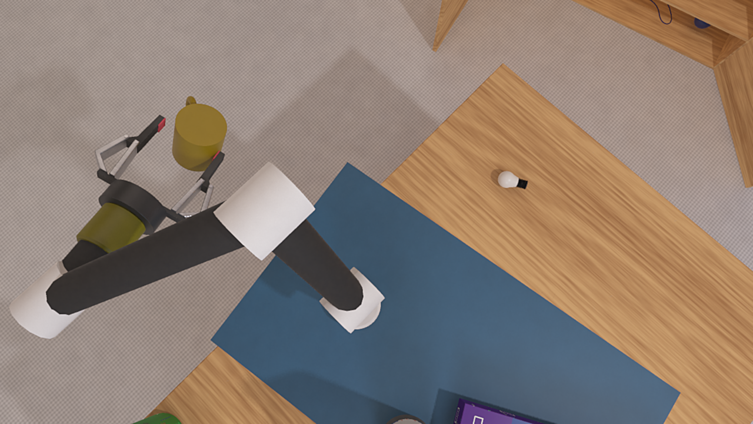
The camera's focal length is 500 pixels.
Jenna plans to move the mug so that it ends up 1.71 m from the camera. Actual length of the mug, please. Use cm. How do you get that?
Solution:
Distance ≈ 72.4 cm
Edge pixels: (181, 165), (212, 107)
Size in pixels = √((212 - 181)² + (165 - 107)²) = 66 px
Actual size = distance · size in pixels / focal length = 72.4 · 66 / 500 = 9.6 cm
